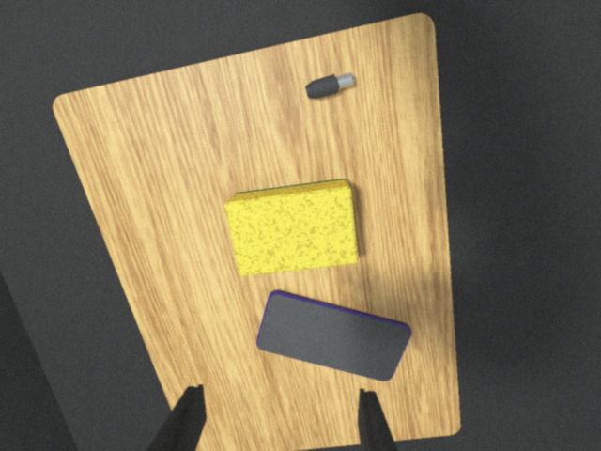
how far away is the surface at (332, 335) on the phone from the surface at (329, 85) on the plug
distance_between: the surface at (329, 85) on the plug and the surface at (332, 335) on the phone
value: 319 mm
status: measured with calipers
319 mm

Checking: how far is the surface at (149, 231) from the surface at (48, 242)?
147 mm

